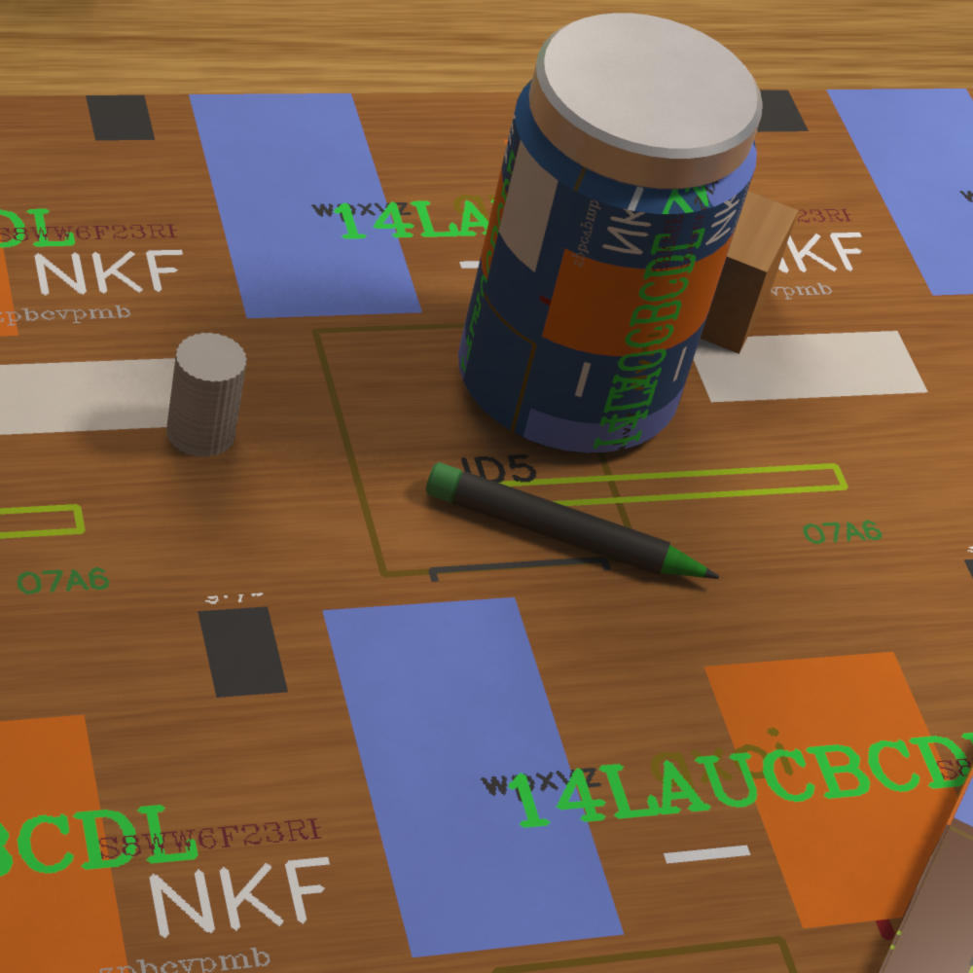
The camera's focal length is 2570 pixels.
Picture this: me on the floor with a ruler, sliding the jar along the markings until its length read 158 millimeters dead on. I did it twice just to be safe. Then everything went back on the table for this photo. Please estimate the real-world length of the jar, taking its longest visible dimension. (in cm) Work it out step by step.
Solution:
Actual size = 15.8 cm, as given
No estimate is needed, so the answer is 15.8 cm.
